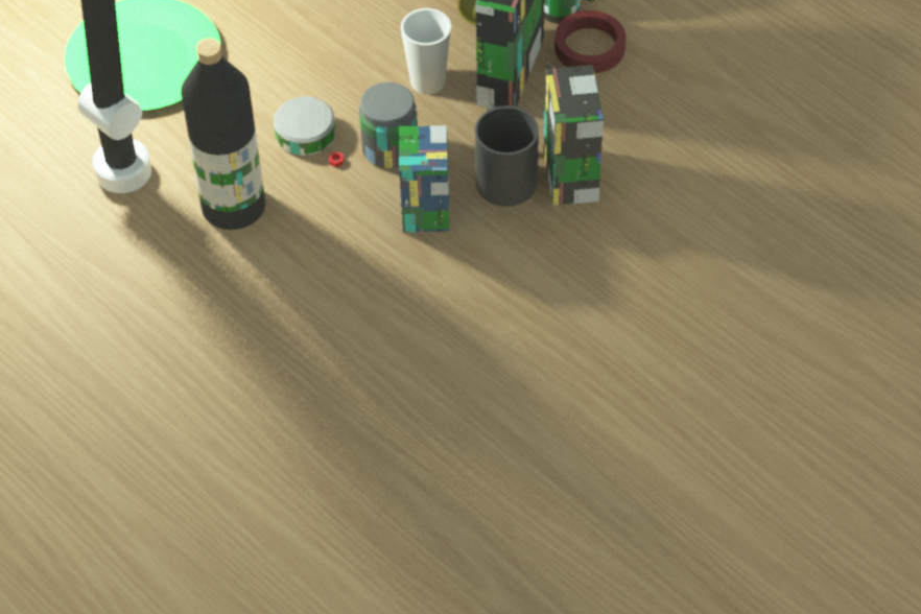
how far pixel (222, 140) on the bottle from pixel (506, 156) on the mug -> approximately 37 centimetres
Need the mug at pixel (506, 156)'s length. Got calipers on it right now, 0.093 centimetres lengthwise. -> It looks closer to 13 centimetres, so I'd double-check that 0.093 centimetres.
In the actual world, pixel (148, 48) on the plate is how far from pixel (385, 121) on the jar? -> approximately 43 centimetres
